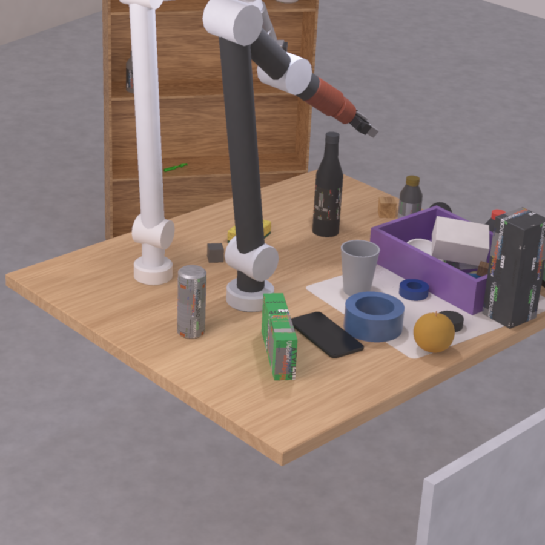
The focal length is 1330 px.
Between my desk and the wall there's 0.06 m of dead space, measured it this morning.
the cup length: 0.11 m
